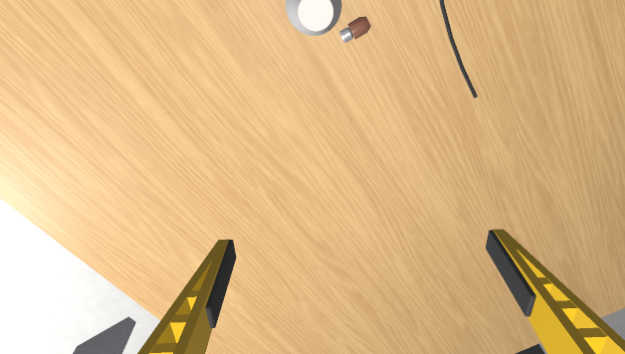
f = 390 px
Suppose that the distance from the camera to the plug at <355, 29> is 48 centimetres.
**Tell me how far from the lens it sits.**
48 centimetres

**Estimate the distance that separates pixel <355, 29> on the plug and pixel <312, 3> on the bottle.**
approx. 16.1 centimetres

